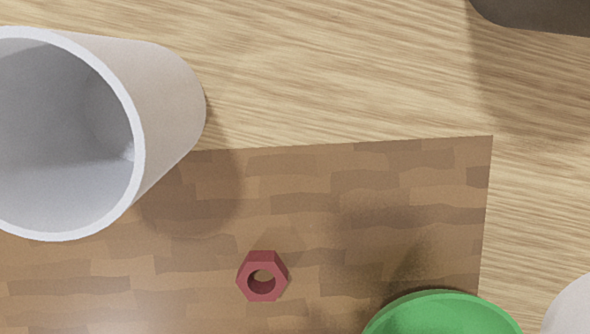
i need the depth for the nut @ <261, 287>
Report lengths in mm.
226 millimeters.
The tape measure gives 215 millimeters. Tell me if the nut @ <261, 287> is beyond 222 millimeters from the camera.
Nope.
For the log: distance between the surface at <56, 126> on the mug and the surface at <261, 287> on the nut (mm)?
129 millimeters.
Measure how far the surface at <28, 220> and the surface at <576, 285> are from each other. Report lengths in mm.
268 millimeters.
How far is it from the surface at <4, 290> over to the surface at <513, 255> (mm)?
291 millimeters.
